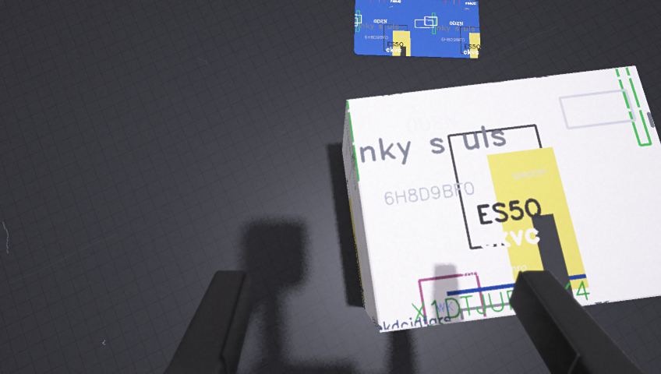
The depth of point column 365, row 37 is 24.8 cm.
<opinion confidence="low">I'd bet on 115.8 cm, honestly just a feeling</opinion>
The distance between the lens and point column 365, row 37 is 24.8 cm.
